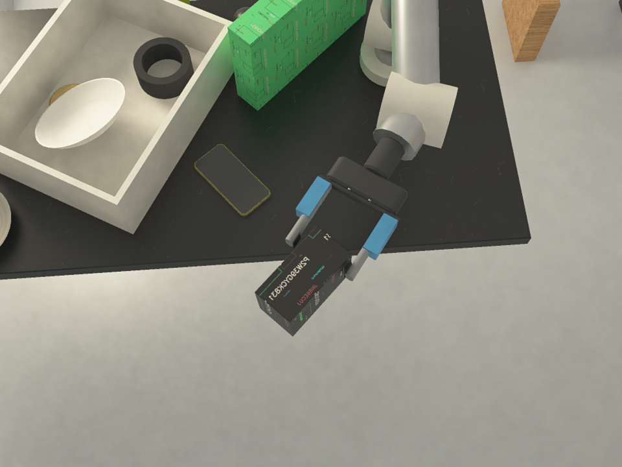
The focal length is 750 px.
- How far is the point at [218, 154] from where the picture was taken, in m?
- 1.356 m.
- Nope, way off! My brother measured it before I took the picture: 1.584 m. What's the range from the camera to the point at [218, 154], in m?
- 1.584 m.
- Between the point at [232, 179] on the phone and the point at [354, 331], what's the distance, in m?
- 1.039 m.
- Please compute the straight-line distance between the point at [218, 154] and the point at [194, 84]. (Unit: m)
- 0.16 m.
